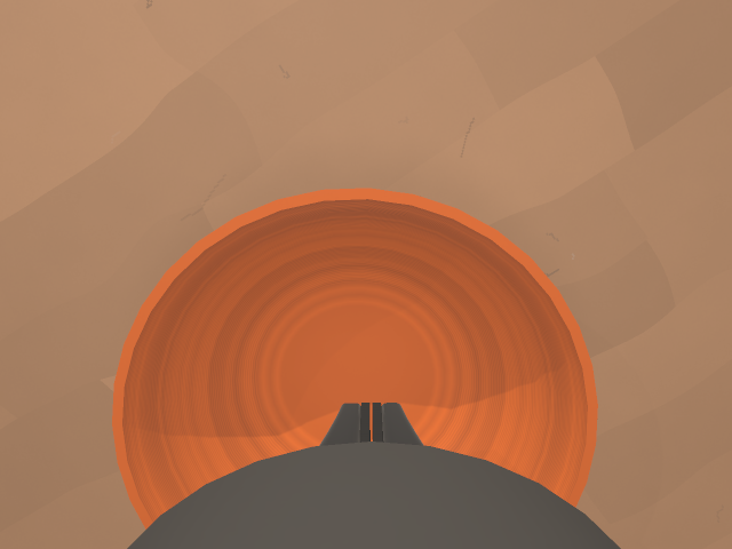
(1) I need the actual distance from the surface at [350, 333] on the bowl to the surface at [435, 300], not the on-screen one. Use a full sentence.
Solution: Measured point to point, the surface at [350, 333] on the bowl and the surface at [435, 300] are 3.4 cm apart.
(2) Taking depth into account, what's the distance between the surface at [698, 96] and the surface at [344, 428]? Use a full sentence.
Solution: The straight-line distance between the surface at [698, 96] and the surface at [344, 428] is 16.8 cm.
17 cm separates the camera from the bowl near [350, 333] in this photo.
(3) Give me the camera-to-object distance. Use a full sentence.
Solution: The camera is separated from the bowl near [350, 333] by 17 cm.
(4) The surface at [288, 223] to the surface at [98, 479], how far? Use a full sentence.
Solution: The straight-line distance between the surface at [288, 223] and the surface at [98, 479] is 14 cm.
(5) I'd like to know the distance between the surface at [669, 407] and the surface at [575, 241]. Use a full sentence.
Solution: The Euclidean distance from the surface at [669, 407] to the surface at [575, 241] measures 7.9 cm.
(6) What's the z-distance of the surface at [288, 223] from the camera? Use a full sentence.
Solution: The camera is separated from the surface at [288, 223] by 13.3 cm.
